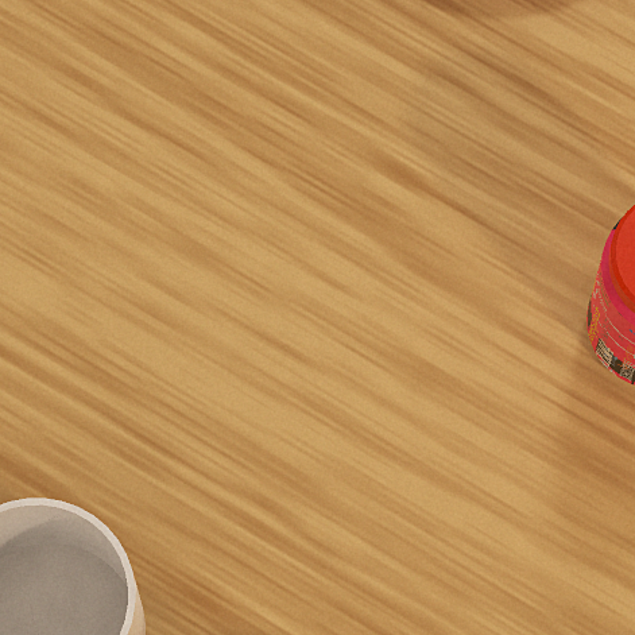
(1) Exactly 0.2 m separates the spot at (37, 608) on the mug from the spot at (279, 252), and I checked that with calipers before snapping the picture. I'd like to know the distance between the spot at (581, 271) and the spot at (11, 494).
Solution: I get 0.28 m.
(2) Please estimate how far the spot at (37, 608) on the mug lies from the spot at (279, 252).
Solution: The answer is 0.2 m.
